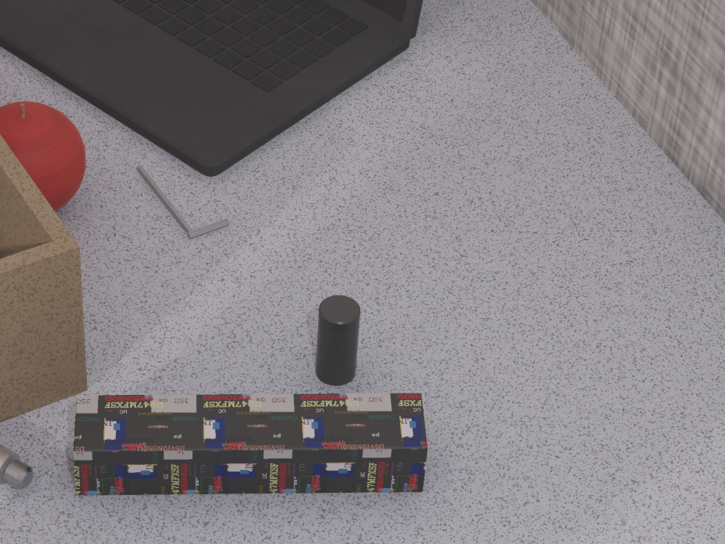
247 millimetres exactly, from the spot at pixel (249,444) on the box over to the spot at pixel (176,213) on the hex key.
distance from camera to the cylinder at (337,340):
1227 millimetres
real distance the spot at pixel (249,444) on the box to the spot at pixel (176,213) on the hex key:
247 millimetres
